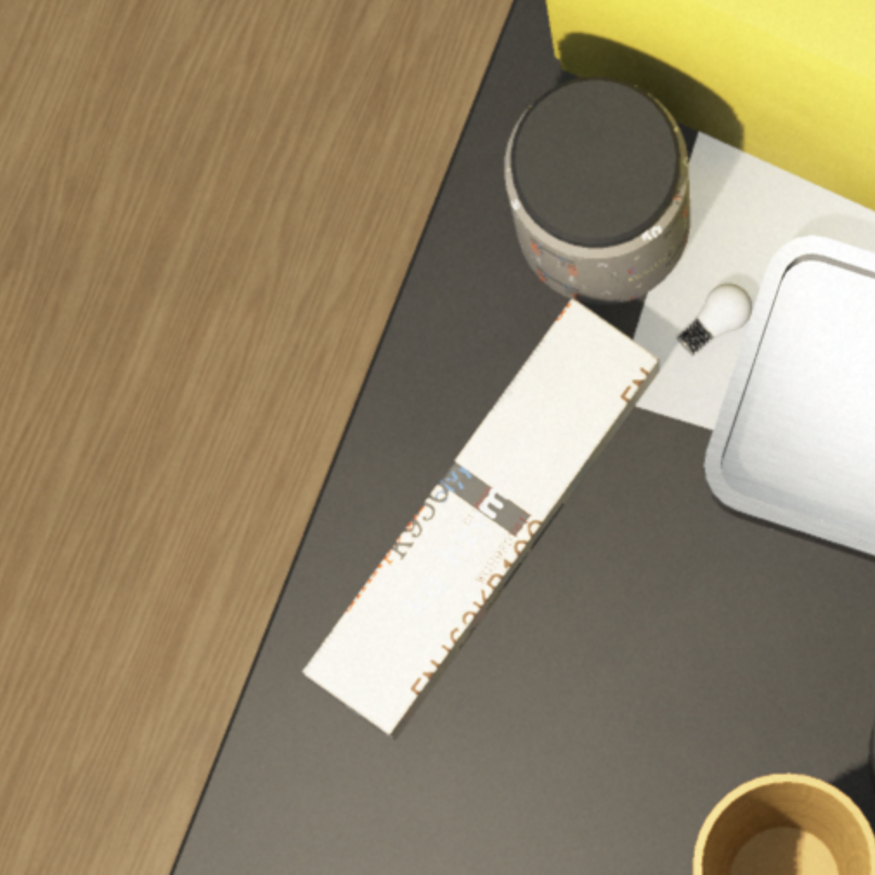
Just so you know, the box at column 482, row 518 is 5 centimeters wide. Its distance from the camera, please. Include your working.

Real size = 5.0 cm, as given
Endpoints: (437, 486), (529, 552)
Size in the image = √((529 − 437)² + (552 − 486)²) = 113 px
Focal length ≈ 6170 px
Distance = focal length × real size ÷ size in the image = 6170 × 5.0 ÷ 113 = 273.0 cm
